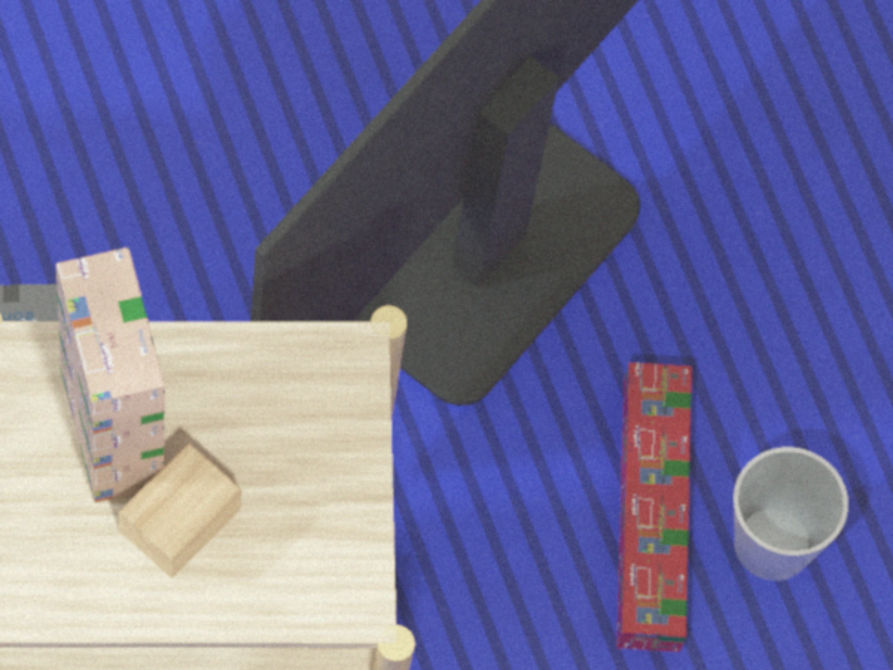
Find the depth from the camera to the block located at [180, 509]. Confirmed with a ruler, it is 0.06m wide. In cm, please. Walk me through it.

Physical size ≈ 6.0 cm, as given
Opposite edges: (139, 550), (219, 470)
Size in the image = √((219 - 139)² + (550 - 470)²) = 113 px
Focal length ≈ 4390 px
Depth = focal length · physical size / size in the image = 4390 · 6.0 / 113 = 233.1 cm
